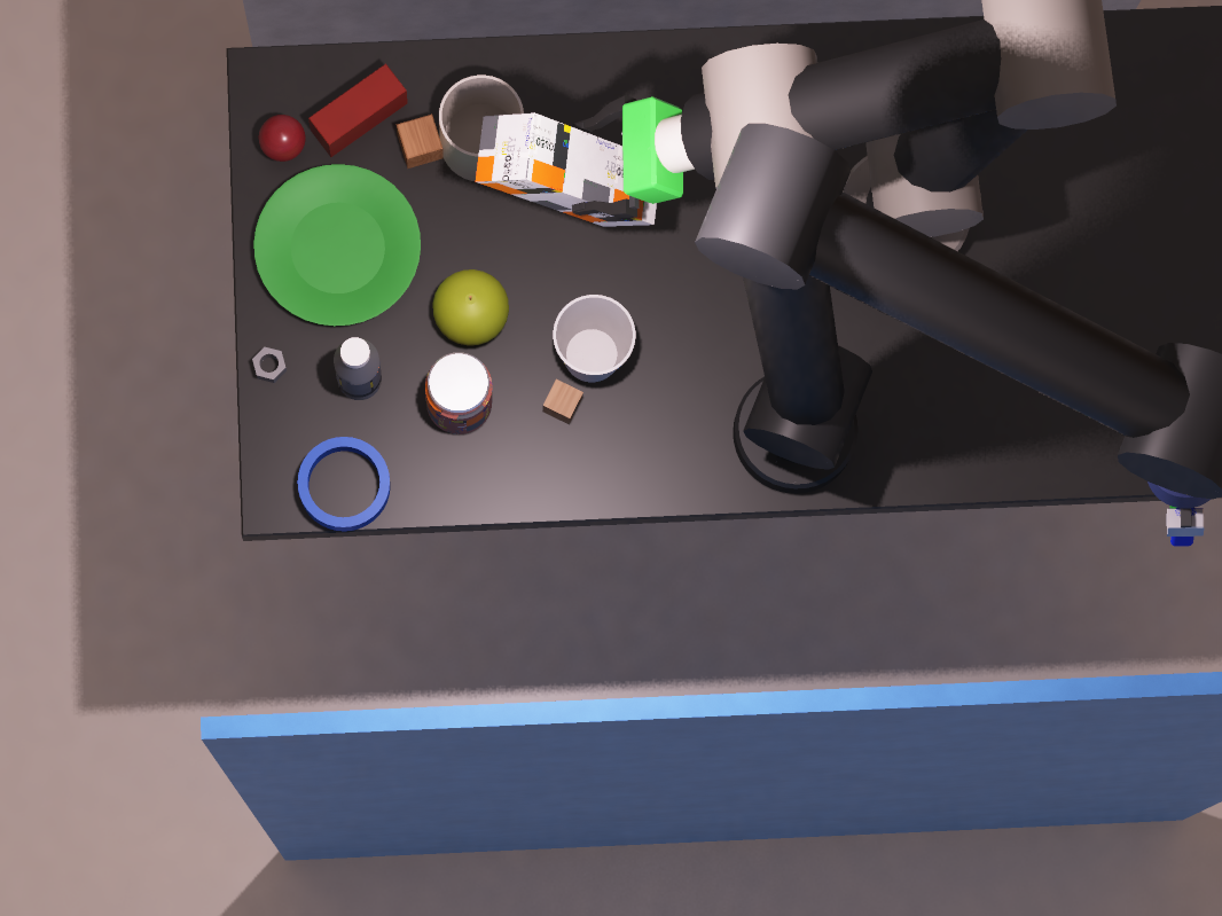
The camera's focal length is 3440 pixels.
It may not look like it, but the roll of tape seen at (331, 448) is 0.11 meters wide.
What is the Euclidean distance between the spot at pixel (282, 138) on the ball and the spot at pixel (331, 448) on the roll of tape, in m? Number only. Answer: 0.39
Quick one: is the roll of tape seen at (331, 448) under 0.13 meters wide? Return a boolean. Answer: True
